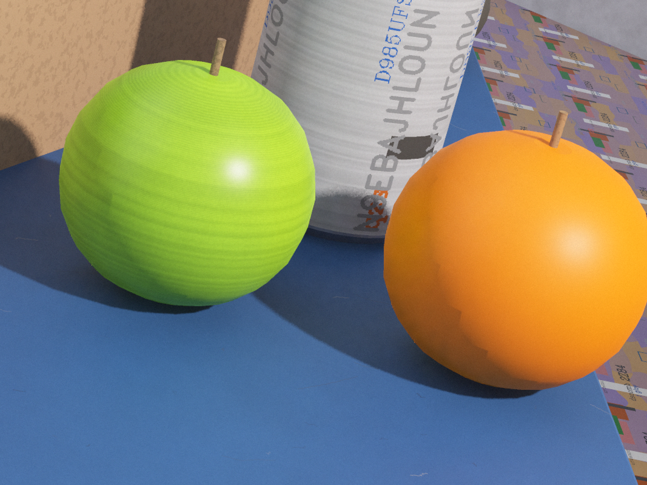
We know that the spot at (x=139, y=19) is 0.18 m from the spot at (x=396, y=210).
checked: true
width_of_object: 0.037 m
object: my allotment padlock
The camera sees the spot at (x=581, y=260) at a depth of 0.626 m.
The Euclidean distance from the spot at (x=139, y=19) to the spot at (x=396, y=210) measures 0.18 m.
